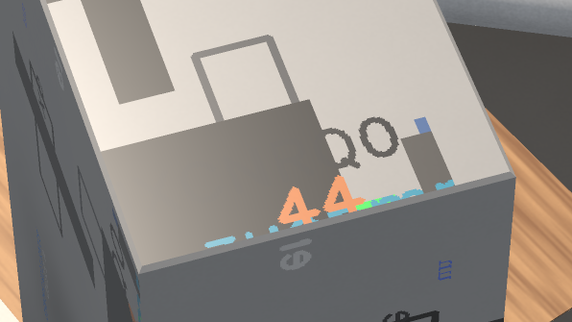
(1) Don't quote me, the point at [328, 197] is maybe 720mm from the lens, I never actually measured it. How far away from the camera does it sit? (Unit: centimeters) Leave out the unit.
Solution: 54.8
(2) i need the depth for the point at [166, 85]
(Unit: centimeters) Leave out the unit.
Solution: 56.2
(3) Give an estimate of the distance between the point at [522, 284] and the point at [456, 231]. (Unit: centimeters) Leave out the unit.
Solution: 18.5
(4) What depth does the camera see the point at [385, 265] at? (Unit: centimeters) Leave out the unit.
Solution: 56
